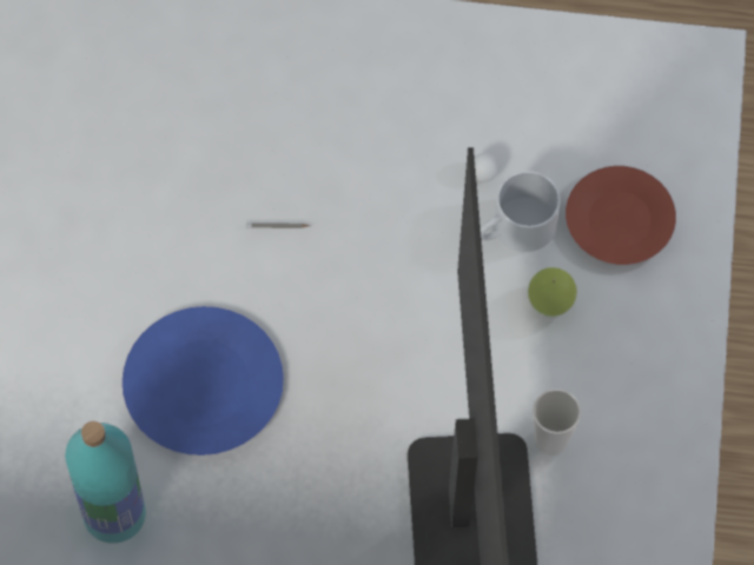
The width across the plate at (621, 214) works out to 0.16 m.
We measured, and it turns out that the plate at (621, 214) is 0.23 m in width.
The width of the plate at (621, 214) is 0.23 m.
